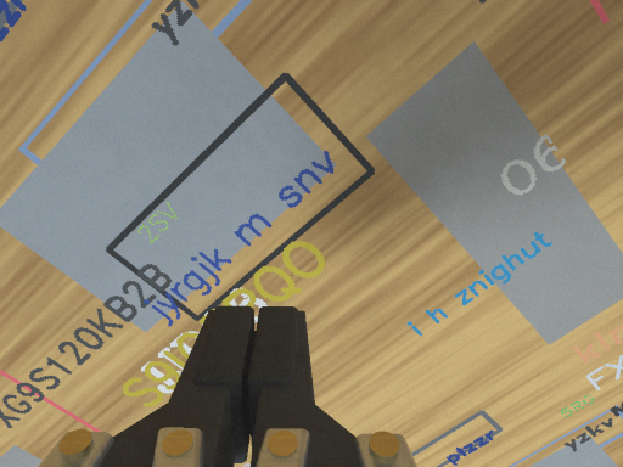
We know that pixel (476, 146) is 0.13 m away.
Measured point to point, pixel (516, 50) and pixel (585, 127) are 0.03 m apart.
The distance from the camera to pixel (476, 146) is 0.13 m.
